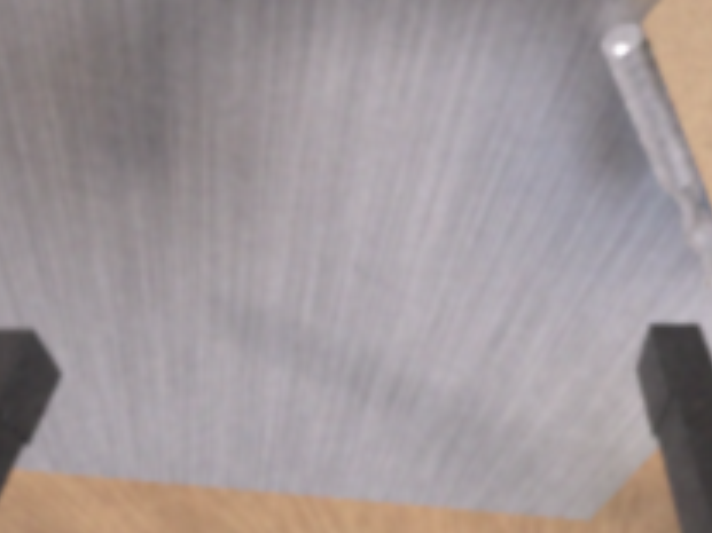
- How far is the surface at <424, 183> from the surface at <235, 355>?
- 7.7 cm
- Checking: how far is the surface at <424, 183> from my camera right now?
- 13.2 cm
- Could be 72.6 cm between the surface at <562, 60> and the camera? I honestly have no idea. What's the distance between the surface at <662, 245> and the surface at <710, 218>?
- 1.3 cm
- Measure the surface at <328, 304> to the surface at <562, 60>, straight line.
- 8.1 cm
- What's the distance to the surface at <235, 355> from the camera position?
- 18.5 cm
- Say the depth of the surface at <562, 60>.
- 10.7 cm
